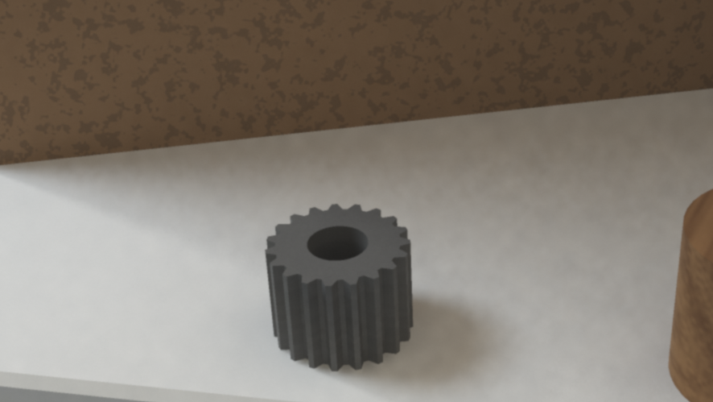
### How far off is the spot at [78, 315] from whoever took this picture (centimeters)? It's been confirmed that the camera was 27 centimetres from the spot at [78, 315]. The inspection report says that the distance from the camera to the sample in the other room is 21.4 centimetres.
27

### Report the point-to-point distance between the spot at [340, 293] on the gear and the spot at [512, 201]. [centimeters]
6.9

